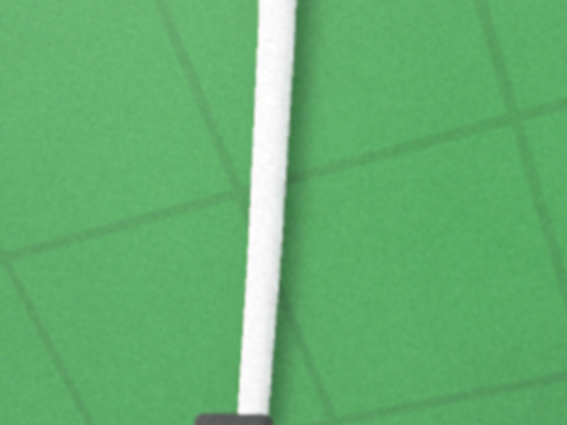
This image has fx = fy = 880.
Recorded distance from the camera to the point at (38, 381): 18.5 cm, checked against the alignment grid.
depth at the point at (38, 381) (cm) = 18.5
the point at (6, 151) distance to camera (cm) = 16.5
